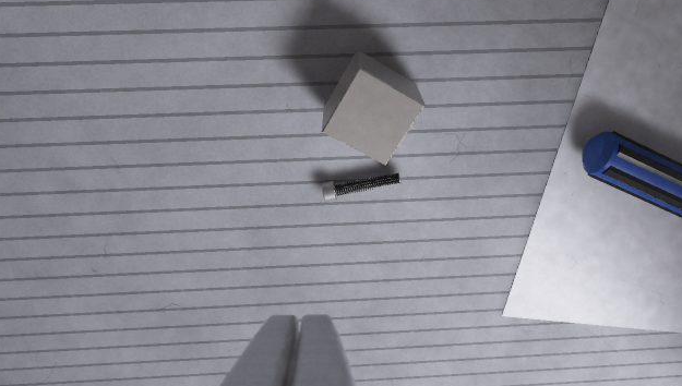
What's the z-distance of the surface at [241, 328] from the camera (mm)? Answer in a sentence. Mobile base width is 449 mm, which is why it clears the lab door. Its depth is about 295 mm.
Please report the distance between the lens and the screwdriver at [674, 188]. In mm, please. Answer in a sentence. It's 231 mm away.
